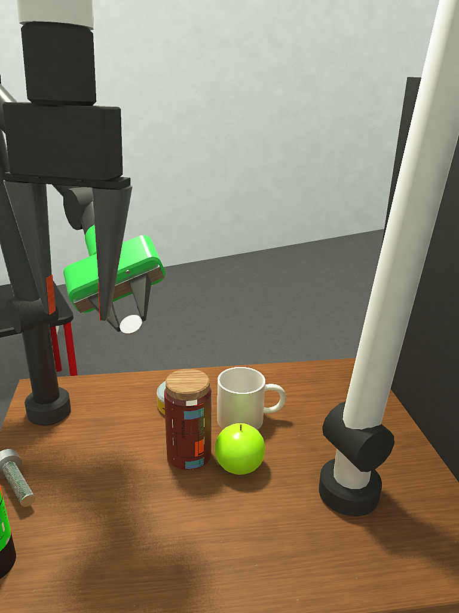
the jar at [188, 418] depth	73.4 centimetres
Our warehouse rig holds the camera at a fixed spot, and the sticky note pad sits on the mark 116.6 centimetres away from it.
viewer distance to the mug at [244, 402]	83 centimetres
